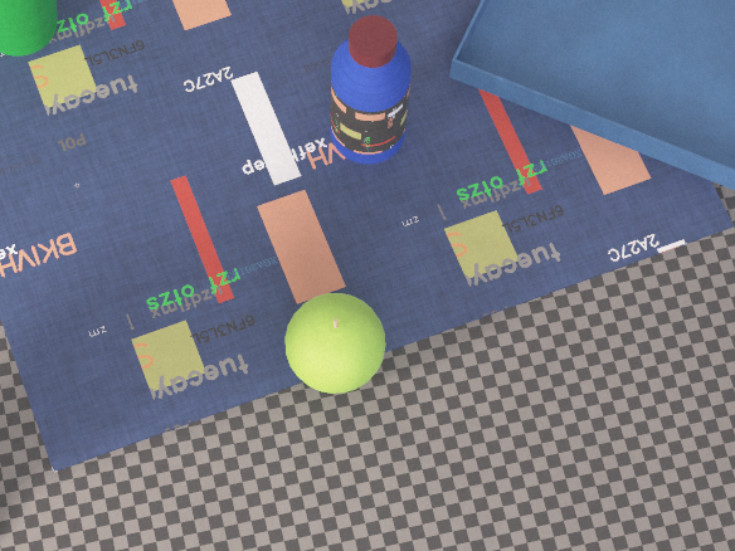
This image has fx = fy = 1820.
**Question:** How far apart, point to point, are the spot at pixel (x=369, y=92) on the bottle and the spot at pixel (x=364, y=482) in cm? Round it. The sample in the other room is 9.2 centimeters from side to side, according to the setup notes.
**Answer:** ~25 centimeters

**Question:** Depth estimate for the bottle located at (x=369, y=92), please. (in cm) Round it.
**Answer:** Close to 116 centimeters.

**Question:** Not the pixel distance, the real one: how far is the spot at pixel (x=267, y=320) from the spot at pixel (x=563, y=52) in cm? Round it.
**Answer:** Roughly 28 centimeters.

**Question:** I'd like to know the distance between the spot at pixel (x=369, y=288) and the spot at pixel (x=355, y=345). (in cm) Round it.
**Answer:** I'd say 8 centimeters.

